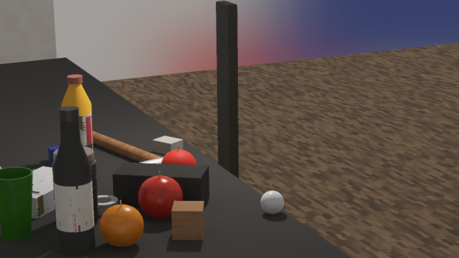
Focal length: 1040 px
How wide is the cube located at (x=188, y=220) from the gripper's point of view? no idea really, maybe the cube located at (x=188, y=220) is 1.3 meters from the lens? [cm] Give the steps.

Depth: about 166.3 cm
Edges: (172, 220), (203, 220)
Apparent size = 203 - 172 = 31 px
Actual size = depth * apparent size / focal length = 166.3 * 31 / 1040 = 5.0 cm
